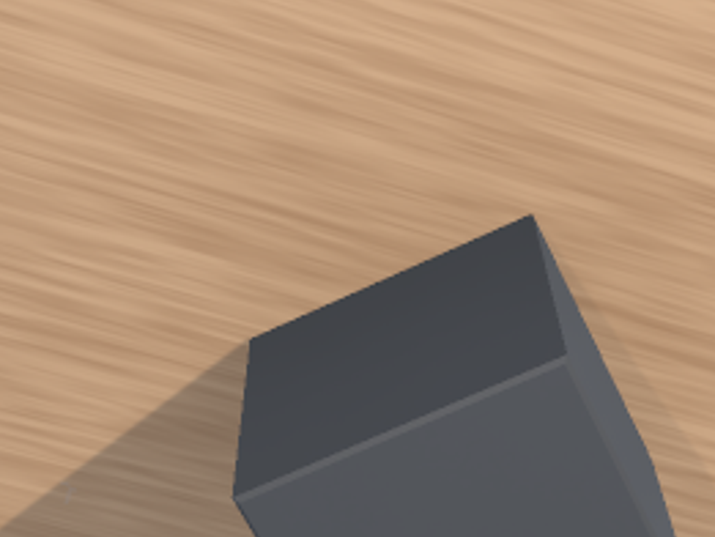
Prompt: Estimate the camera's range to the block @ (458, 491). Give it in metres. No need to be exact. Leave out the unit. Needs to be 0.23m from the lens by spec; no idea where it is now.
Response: 0.18

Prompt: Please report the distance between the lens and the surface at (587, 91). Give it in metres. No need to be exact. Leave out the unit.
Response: 0.2

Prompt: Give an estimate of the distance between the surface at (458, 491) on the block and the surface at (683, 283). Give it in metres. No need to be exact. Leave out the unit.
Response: 0.05

